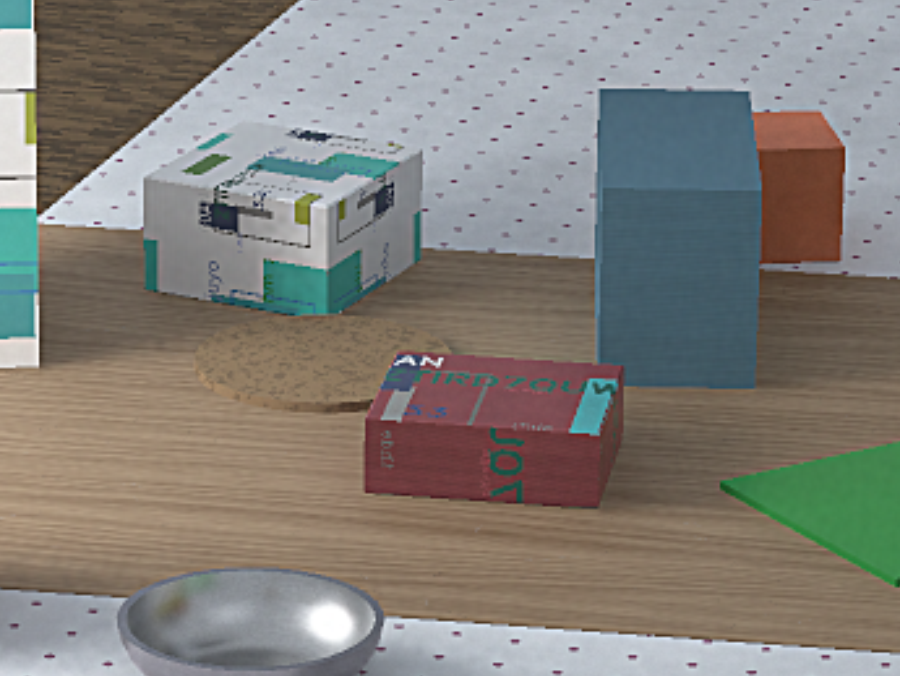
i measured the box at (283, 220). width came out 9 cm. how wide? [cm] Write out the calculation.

Actual size ≈ 9.0 cm, as given
Answer: 9.0 cm
